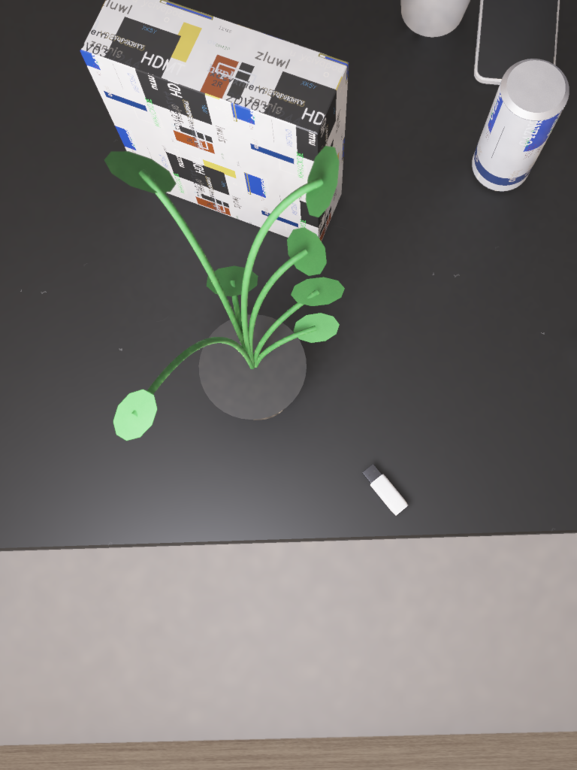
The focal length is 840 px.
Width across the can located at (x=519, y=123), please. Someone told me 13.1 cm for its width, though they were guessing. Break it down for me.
Depth ≈ 68.3 cm
Endpoints: (490, 110), (546, 139)
Apparent size = sqrt((546 - 490)^2 + (139 - 110)^2) = 63 px
True size = depth * apparent size / focal length = 68.3 * 63 / 840 = 5.1 cm
